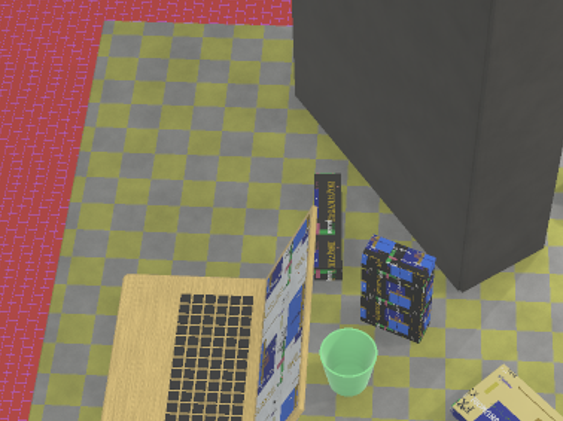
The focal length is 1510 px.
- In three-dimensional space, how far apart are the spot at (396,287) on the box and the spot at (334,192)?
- 0.9 feet
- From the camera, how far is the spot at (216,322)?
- 7.4 feet
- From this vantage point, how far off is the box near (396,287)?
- 7.1 feet
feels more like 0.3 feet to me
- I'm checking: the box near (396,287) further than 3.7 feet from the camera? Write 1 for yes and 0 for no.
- 1
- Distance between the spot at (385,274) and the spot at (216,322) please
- 0.9 feet
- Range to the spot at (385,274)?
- 7.1 feet
